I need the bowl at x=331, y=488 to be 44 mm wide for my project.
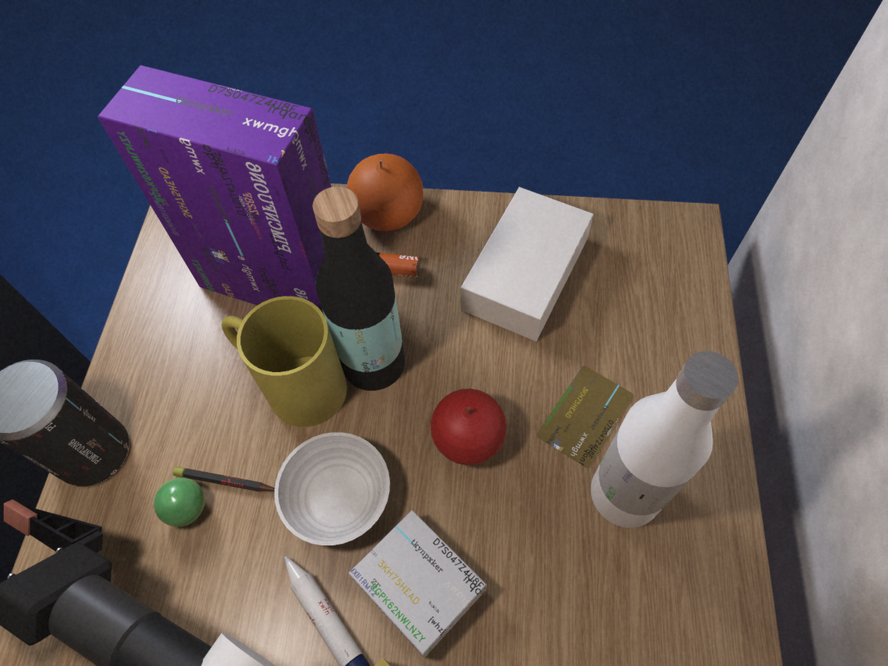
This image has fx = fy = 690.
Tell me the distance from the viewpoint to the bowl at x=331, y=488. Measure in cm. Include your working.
Physical size ≈ 9.5 cm
Edge pixels: (274, 488), (389, 488)
Apparent size = 389 - 274 = 115 px
Depth = focal length · physical size / apparent size = 690 · 9.5 / 115 = 57.0 cm
